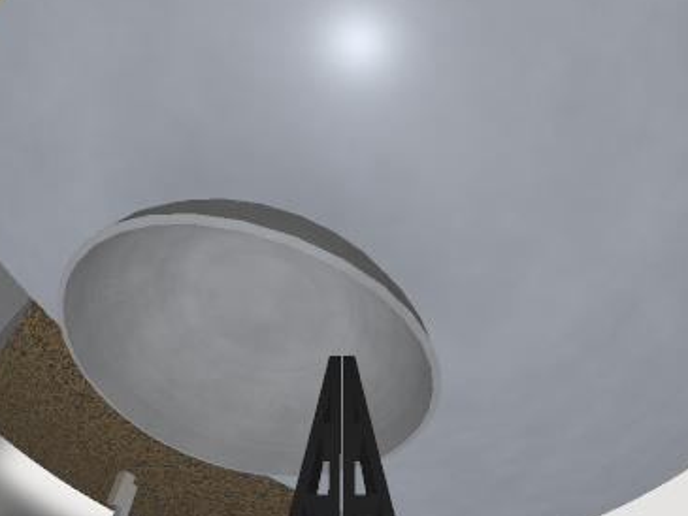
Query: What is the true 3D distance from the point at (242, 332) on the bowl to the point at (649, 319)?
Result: 24.2 cm
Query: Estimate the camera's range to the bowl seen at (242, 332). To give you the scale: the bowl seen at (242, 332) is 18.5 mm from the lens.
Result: I think there's been a mix-up: it looks like 18.5 cm, not 18.5 mm.
